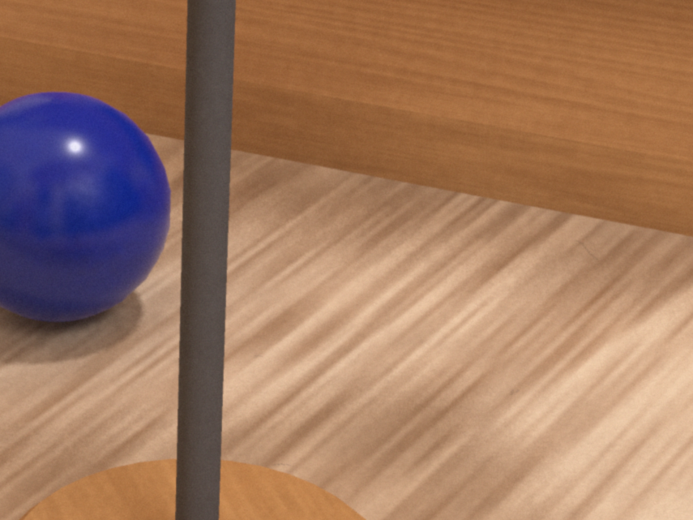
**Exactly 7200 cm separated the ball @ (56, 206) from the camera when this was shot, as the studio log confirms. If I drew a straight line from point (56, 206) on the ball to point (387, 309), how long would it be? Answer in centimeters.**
6.8 cm

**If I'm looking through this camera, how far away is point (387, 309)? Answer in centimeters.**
48.1 cm

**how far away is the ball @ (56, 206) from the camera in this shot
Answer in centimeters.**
Roughly 44.7 cm. The 7200 cm figure must have the wrong number or unit.

